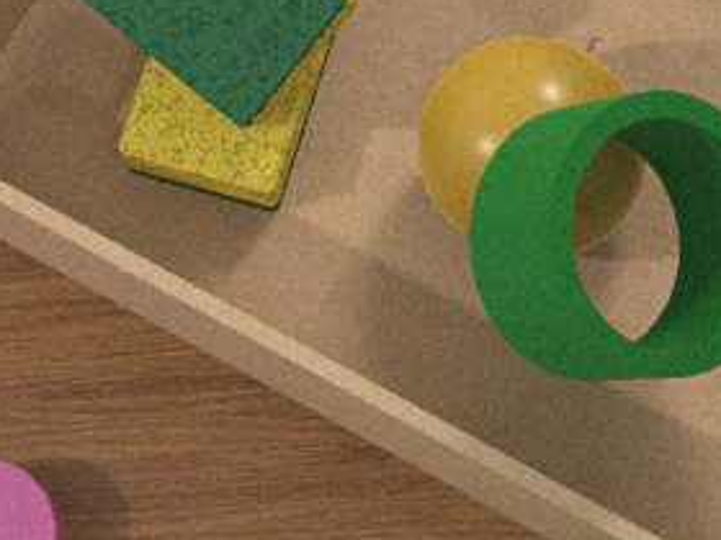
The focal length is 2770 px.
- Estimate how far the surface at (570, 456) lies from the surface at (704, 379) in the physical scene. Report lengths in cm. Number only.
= 5.6
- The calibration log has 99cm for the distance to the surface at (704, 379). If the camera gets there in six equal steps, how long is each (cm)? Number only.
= 16.5
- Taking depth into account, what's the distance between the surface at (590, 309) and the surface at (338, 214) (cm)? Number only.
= 16.3
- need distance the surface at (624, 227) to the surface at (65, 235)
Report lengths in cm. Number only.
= 20.6
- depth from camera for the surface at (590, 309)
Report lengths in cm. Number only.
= 87.4
